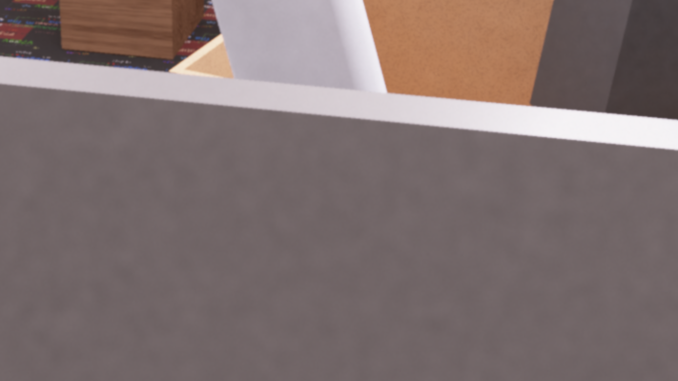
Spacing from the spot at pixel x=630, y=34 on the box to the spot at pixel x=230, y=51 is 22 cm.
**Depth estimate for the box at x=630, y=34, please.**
83.7 cm

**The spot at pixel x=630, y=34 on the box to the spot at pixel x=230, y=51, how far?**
22 cm

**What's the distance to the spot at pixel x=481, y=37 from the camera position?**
99.3 cm

